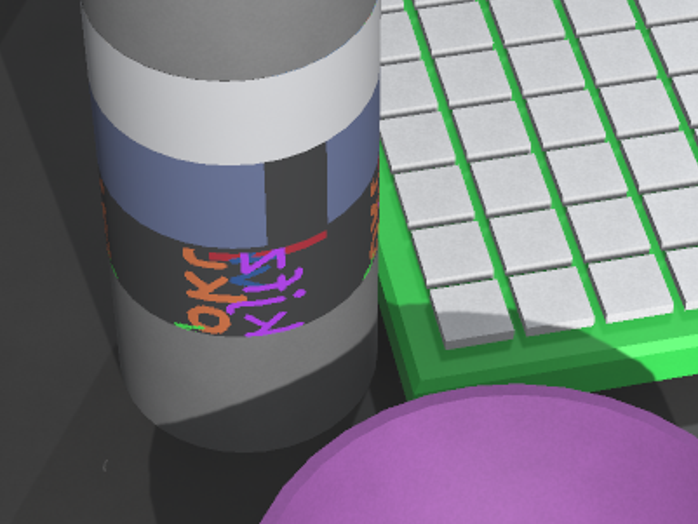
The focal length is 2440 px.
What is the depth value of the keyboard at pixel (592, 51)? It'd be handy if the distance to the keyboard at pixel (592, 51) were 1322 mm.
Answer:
617 mm
